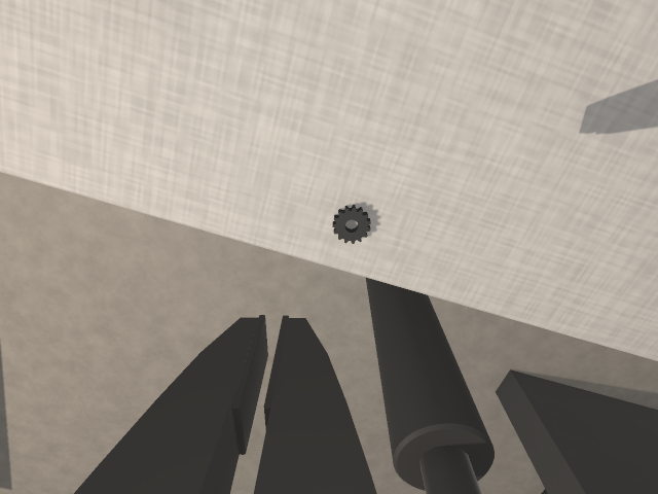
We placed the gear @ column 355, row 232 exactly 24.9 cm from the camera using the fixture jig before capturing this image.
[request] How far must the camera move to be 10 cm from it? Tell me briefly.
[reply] That comes to 14.9 cm.
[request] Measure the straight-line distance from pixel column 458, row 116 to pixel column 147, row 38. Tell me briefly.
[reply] 19 cm
